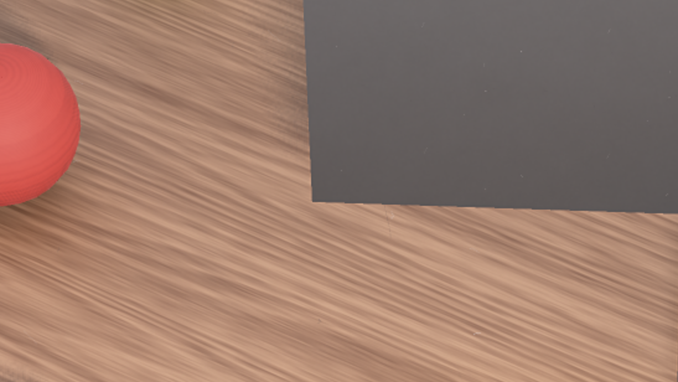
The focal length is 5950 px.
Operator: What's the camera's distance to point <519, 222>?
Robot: About 2.68 m
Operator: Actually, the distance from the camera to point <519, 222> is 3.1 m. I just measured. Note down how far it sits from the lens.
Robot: 3.1 m
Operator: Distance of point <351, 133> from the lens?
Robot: About 2.93 m
